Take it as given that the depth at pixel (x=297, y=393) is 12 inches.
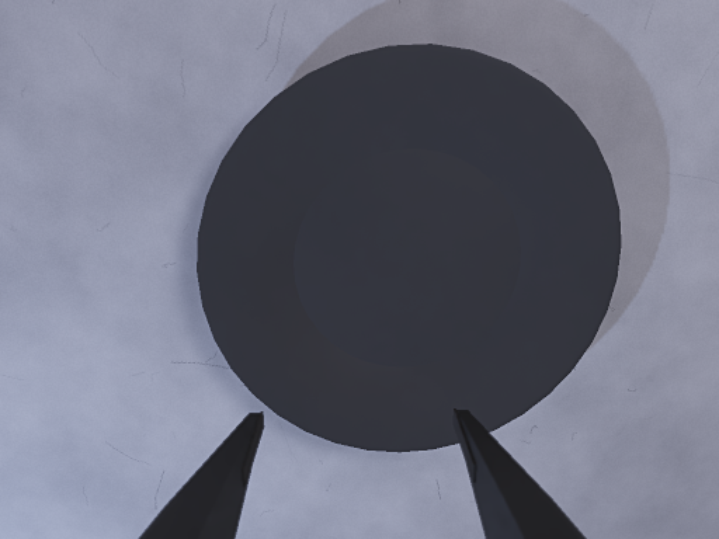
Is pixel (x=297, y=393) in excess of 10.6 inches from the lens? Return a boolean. True
